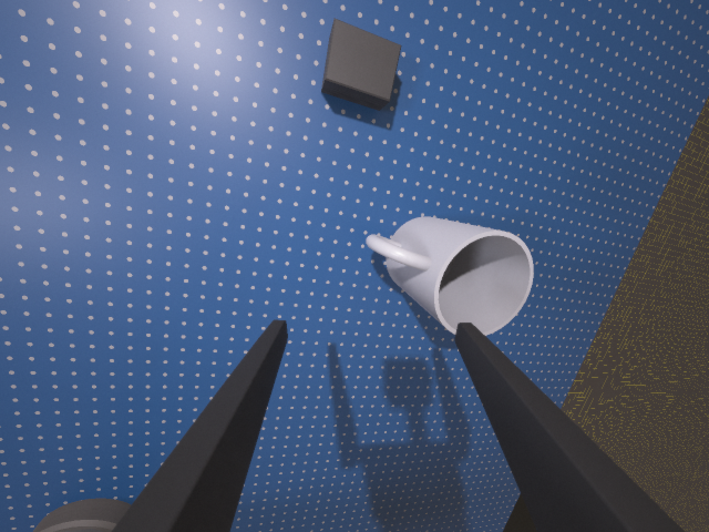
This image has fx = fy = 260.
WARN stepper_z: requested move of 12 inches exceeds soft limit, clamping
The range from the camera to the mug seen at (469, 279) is 9.1 inches.
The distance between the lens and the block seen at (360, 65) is 6.8 inches.
